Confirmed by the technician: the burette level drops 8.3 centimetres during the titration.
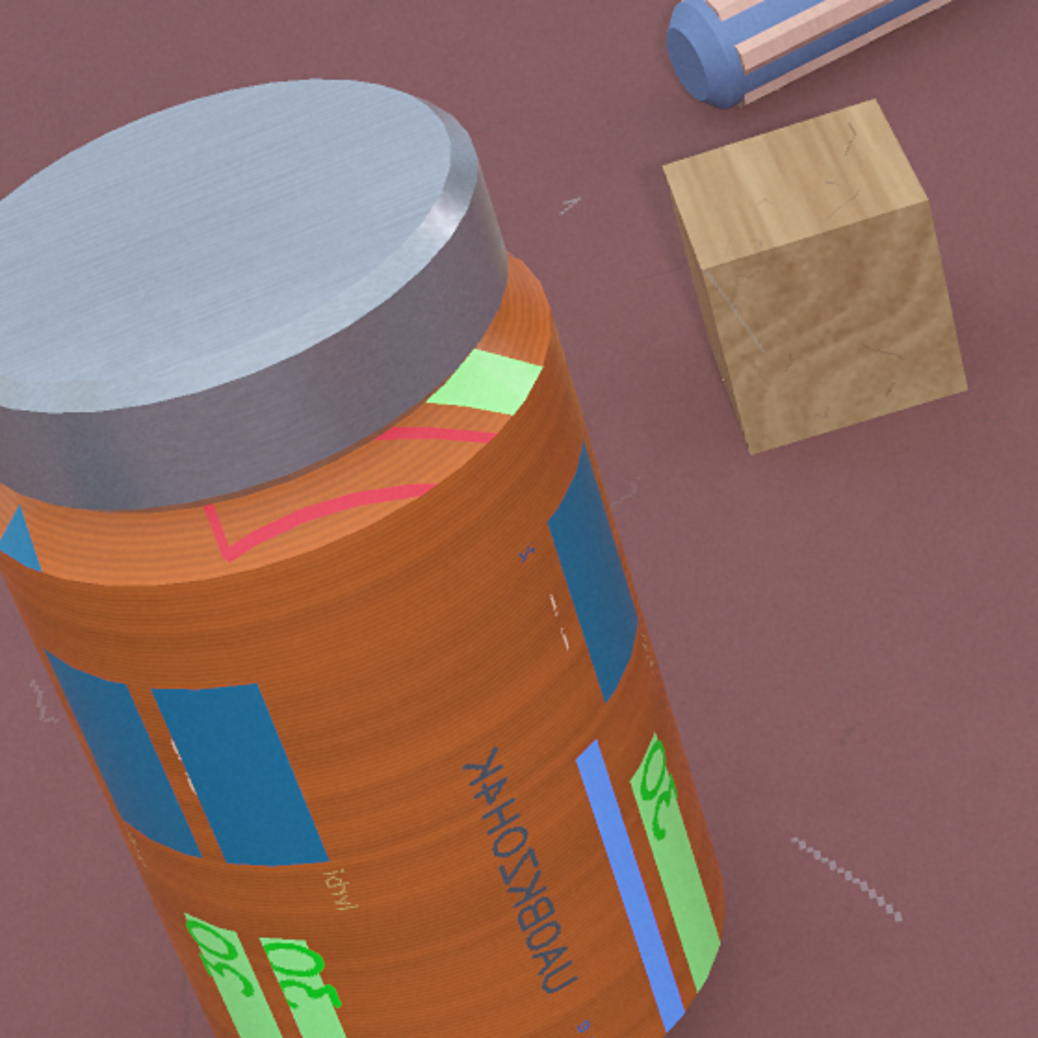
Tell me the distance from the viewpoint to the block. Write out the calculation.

Physical size ≈ 3.2 cm
Edges: (701, 310), (936, 239)
Size in pixels = sqrt((936 - 701)^2 + (310 - 239)^2) = 245 px
Focal length ≈ 2940 px
Depth = focal length * physical size / size in pixels = 2940 * 3.2 / 245 = 38.4 cm
